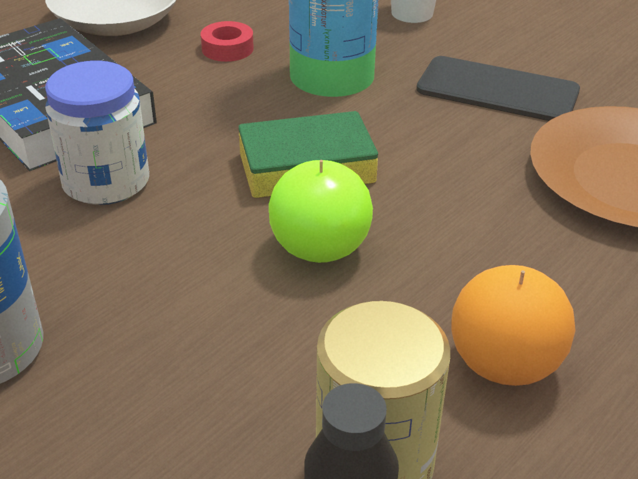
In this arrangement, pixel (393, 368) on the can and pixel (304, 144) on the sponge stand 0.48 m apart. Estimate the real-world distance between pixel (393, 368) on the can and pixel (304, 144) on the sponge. Straight line: 0.48 m.
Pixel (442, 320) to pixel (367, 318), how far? It comes to 0.23 m.
